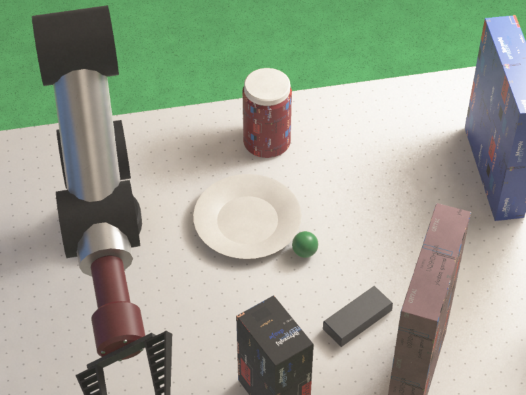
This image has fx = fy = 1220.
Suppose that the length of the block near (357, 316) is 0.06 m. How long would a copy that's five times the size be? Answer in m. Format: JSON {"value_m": 0.3}
